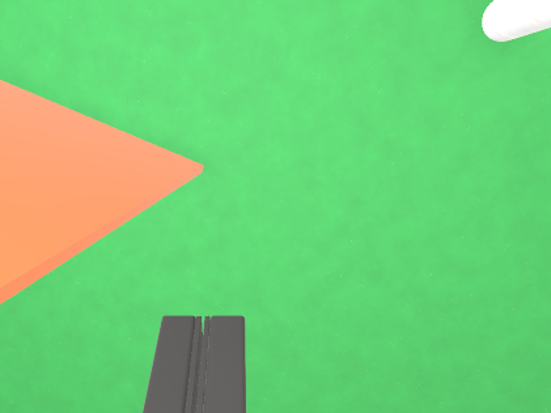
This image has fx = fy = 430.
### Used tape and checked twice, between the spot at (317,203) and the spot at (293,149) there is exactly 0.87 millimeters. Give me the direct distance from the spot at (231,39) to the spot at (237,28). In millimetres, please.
Approximately 29 millimeters.

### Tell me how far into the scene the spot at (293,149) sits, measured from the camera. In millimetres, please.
The spot at (293,149) sits about 1064 millimeters away.

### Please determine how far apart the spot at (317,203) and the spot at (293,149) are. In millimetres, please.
I think there's been a mix-up: it looks like 146 millimeters, not 0.87 millimeters.

